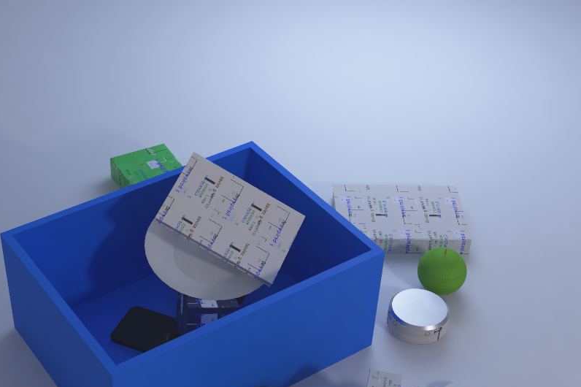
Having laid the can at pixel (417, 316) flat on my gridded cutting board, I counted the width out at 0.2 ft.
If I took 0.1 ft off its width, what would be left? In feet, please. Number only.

0.1

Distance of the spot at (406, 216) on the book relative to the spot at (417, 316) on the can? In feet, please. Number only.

0.6

